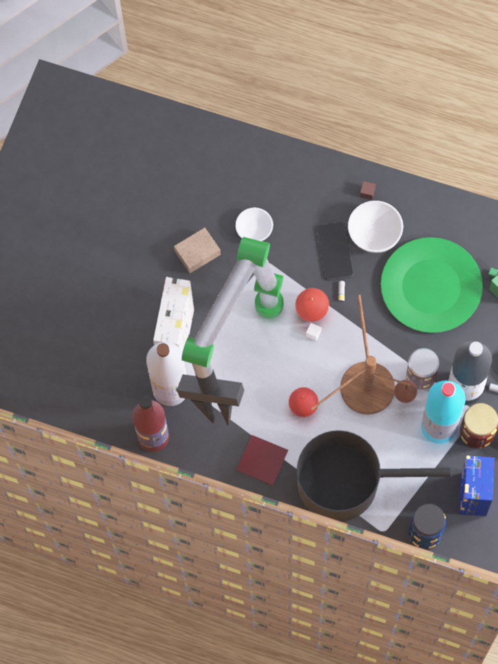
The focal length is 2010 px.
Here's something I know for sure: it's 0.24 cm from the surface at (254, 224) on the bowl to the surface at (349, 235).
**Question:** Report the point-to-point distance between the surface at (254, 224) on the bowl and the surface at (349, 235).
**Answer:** Roughly 0.24 m. The 0.24 cm figure must have the wrong number or unit.

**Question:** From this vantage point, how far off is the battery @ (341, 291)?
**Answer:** 5.03 m.

